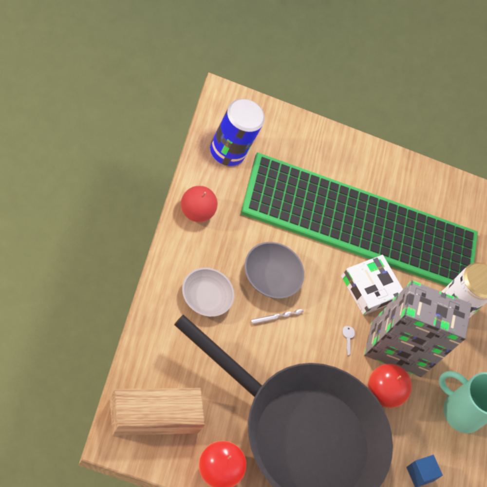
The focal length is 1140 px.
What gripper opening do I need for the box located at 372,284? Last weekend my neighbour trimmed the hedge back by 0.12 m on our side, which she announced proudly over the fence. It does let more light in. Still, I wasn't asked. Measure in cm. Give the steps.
Depth ≈ 196.5 cm
Endpoints: (352, 295), (392, 272)
Apparent size = √((392 - 352)² + (295 - 272)²) = 46 px
Actual size = depth · apparent size / focal length = 196.5 · 46 / 1140 = 7.9 cm
